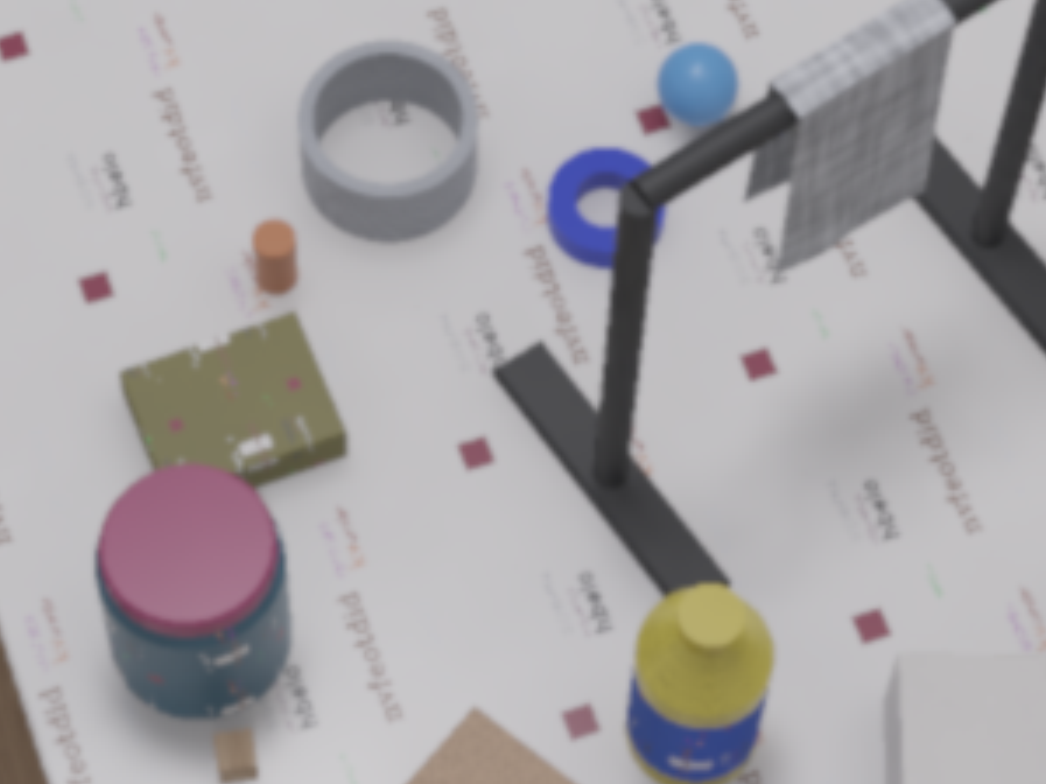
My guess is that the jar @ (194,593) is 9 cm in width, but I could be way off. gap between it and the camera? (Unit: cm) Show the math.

Real span ≈ 8.4 cm
Edge pixels: (101, 601), (286, 583)
Span in the image = √((286 - 101)² + (601 - 583)²) = 186 px
Focal length ≈ 3650 px
Depth = focal length · real span / span in the image = 3650 · 8.4 / 186 = 164.8 cm
